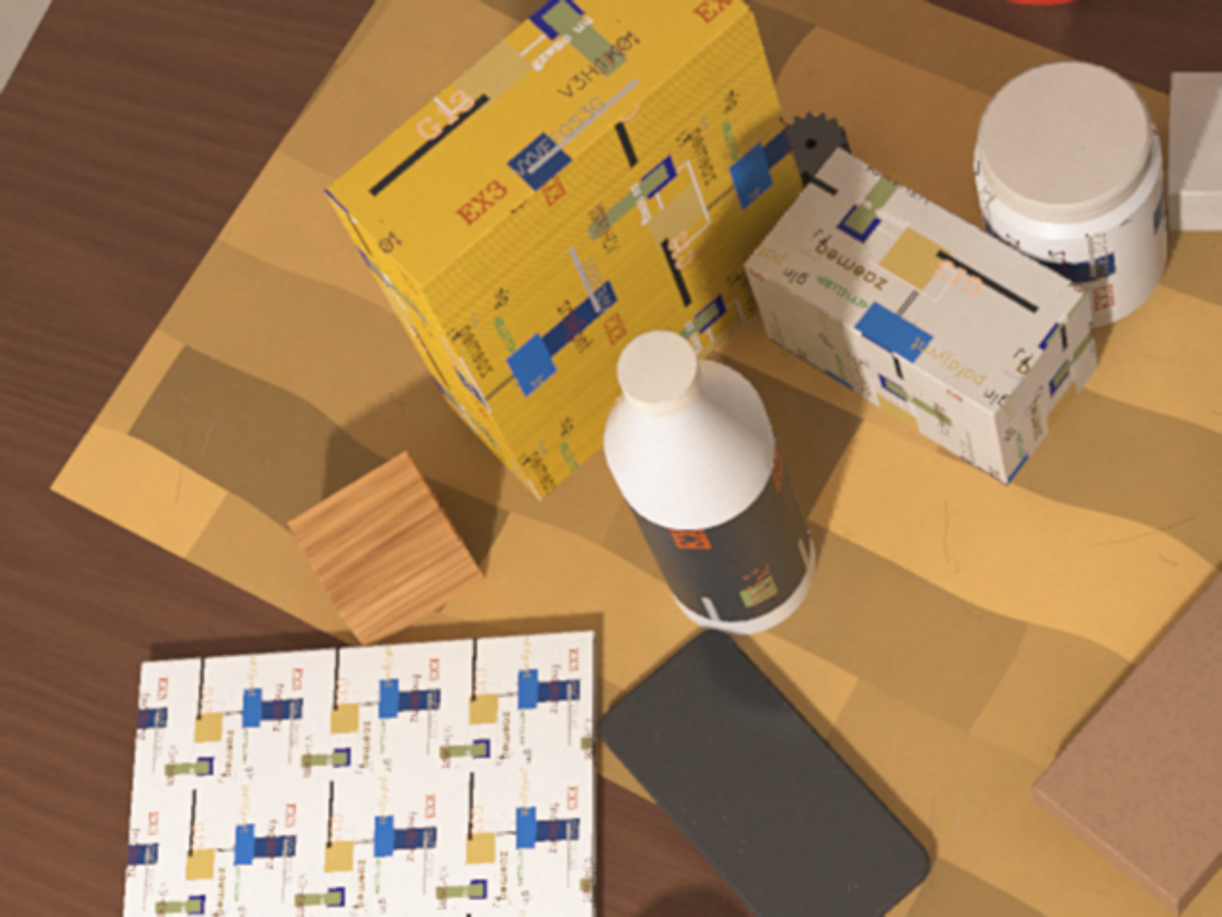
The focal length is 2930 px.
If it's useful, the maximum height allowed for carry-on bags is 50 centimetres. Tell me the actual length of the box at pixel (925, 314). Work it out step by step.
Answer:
Distance: about 124.6 cm
Edge pixels: (777, 222), (1068, 402)
Apparent size = sqrt((1068 - 777)^2 + (402 - 222)^2) = 342 px
Physical size = distance * apparent size / focal length = 124.6 * 342 / 2930 = 14.5 cm
